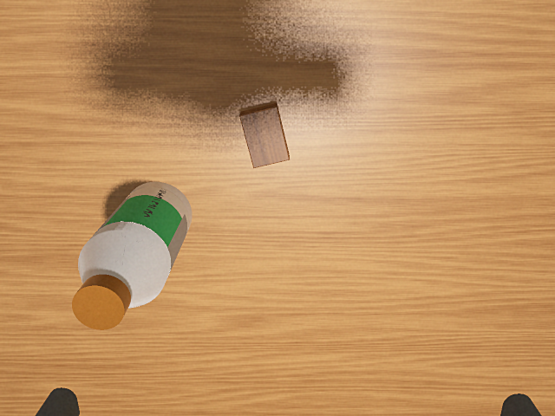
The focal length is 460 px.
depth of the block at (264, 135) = 0.355 m
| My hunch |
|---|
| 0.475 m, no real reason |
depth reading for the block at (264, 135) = 0.355 m
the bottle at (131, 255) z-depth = 0.287 m
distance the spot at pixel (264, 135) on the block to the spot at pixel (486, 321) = 0.281 m
